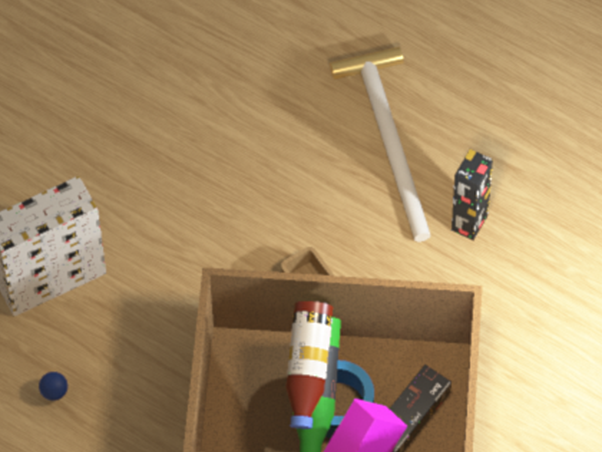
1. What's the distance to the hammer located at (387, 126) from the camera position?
4.88 metres
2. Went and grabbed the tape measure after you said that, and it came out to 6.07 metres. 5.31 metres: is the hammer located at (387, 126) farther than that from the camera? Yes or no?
yes
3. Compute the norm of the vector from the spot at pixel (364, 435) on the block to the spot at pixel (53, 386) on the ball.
0.59 metres
